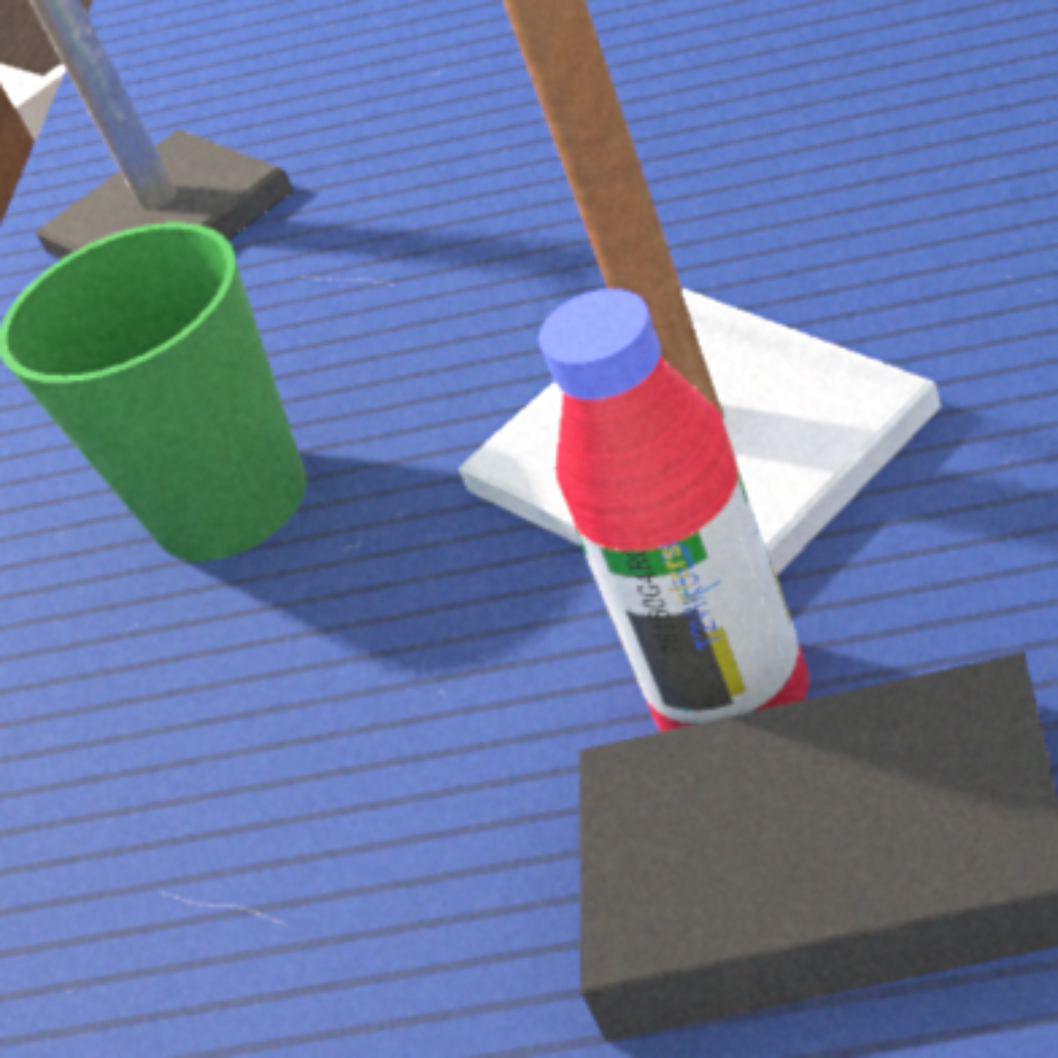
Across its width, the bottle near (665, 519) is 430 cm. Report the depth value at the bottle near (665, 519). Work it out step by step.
430 cm can't be right, so I'll go by the picture.
True span ≈ 4.8 cm
Edge pixels: (581, 537), (744, 479)
Span in the image = √((744 - 581)² + (537 - 479)²) = 173 px
Focal length ≈ 2160 px
Distance from the camera = focal length · true span / span in the image = 2160 · 4.8 / 173 = 59.9 cm
